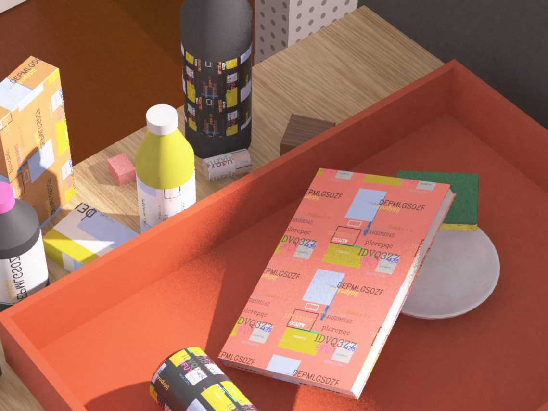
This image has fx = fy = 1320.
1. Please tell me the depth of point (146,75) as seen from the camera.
2.77 meters
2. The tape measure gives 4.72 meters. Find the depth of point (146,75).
4.72 meters
